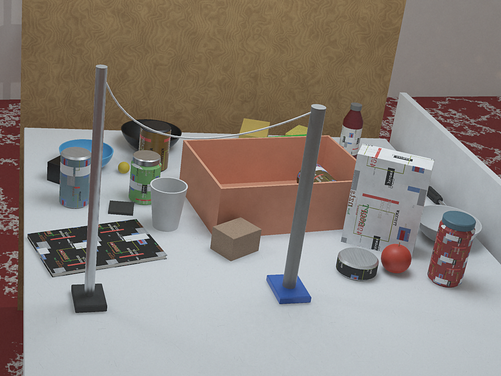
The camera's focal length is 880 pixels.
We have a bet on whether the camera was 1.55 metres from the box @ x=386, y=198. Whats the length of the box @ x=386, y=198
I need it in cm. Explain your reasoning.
Depth ≈ 189.1 cm
Edge pixels: (375, 249), (397, 151)
Size in pixels = √((397 - 375)² + (249 - 151)²) = 100 px
True size = depth × size in pixels / focal length = 189.1 × 100 / 880 = 21.5 cm
